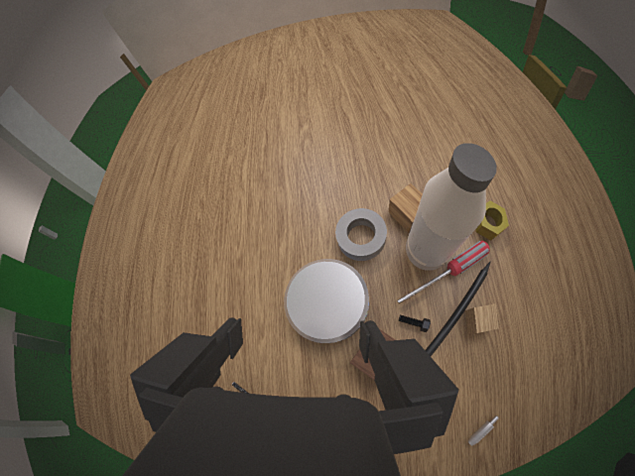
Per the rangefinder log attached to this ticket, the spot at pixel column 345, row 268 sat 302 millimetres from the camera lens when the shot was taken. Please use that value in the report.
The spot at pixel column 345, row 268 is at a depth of 302 millimetres.
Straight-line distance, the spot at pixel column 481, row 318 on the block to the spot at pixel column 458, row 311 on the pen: 34 millimetres.
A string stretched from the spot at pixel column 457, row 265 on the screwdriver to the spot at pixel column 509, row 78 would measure 577 millimetres.
